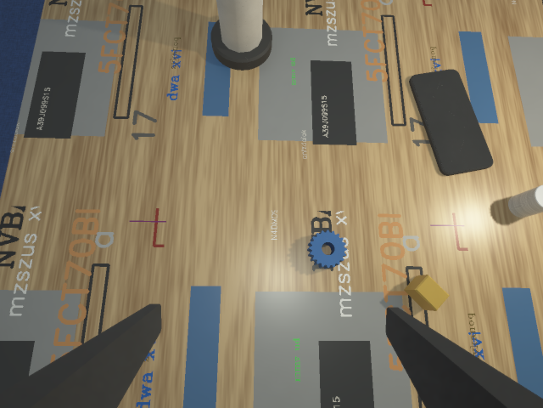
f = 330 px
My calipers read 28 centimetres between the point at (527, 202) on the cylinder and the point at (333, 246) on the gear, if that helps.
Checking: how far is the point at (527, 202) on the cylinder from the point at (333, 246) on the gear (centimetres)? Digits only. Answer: 28
